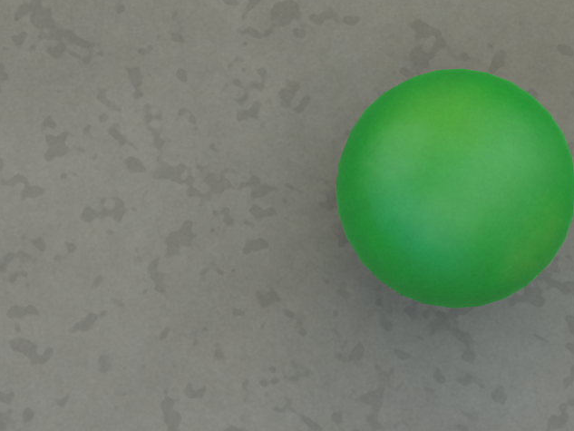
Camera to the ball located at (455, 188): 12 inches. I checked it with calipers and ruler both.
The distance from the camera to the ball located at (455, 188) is 12 inches.
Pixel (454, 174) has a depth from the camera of 12 inches.
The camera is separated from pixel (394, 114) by 12 inches.
